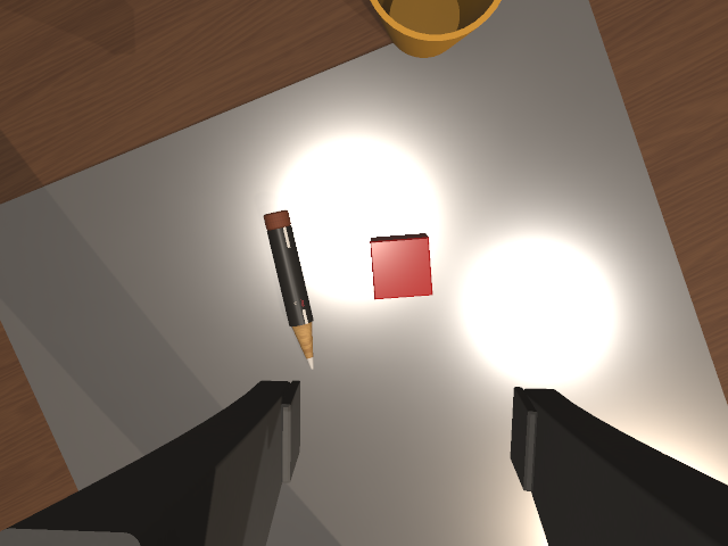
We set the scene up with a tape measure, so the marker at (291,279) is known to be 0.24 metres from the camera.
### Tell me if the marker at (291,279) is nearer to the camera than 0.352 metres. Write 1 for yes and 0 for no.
1

